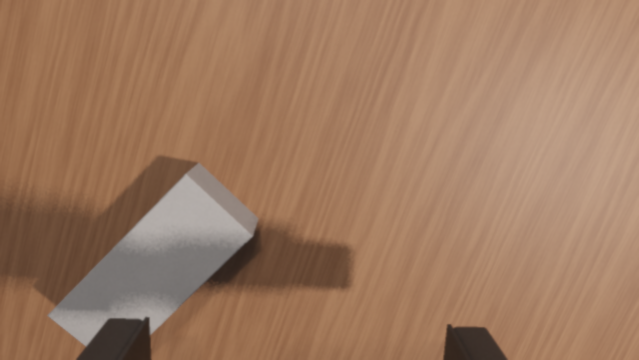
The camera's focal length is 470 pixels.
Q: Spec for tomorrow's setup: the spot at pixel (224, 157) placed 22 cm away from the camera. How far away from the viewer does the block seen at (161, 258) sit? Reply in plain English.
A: I'd estimate 18 cm.
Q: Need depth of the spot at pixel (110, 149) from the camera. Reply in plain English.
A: Around 19.3 cm.
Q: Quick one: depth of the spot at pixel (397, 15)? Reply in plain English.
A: It's roughly 18.4 cm from the lens.
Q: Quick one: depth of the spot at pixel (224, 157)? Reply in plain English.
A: About 19.5 cm.
